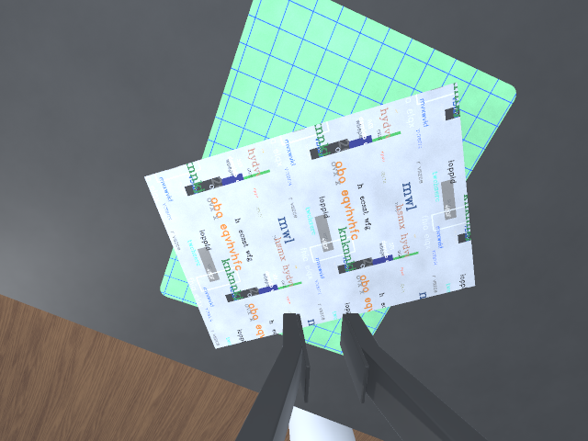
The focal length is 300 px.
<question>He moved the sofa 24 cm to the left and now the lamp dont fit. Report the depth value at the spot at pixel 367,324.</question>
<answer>35.2 cm.</answer>
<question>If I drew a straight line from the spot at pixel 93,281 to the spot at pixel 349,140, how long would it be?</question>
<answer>30.3 cm.</answer>
